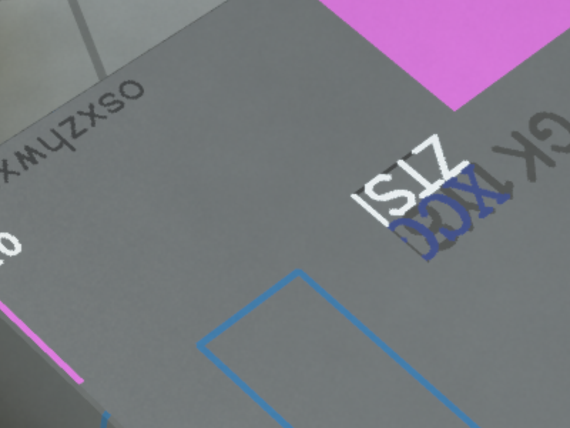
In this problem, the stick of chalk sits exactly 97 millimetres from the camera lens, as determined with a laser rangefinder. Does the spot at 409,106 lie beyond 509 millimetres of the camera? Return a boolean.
false
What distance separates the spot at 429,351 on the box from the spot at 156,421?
~55 millimetres
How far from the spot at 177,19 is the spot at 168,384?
~149 millimetres
